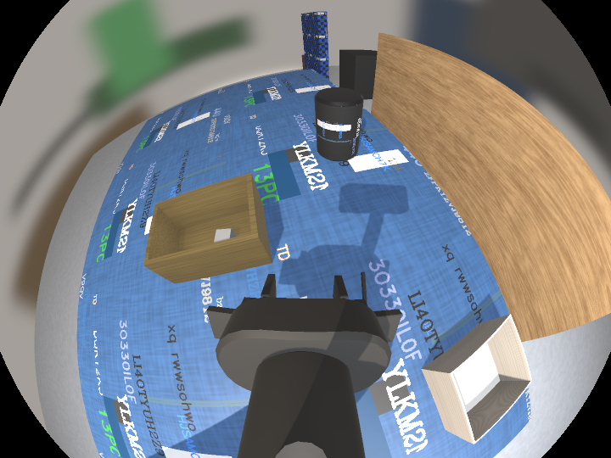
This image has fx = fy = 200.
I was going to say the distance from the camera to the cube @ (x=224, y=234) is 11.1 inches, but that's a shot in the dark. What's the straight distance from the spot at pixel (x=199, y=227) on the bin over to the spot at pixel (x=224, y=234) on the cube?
2.6 inches
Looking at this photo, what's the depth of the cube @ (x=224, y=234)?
9.5 inches
